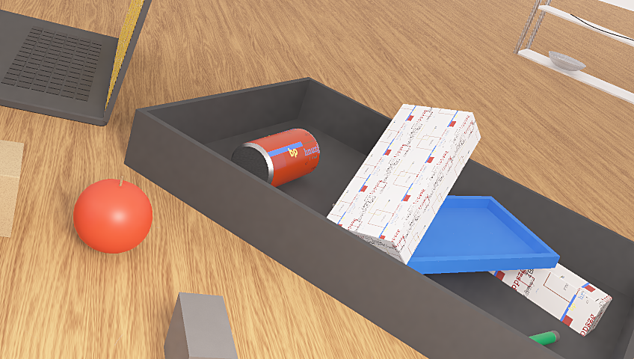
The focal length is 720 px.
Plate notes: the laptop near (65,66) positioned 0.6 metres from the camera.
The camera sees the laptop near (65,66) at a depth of 0.6 metres.
